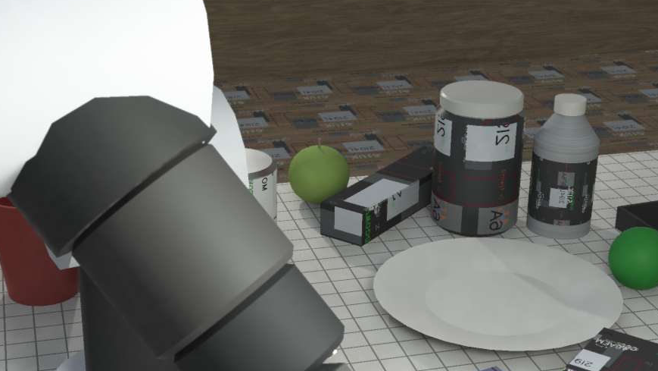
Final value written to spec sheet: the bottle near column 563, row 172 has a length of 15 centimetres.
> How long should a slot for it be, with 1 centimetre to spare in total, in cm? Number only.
16
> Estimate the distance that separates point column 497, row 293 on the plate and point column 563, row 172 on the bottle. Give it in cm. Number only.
17
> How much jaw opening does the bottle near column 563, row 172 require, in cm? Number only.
6
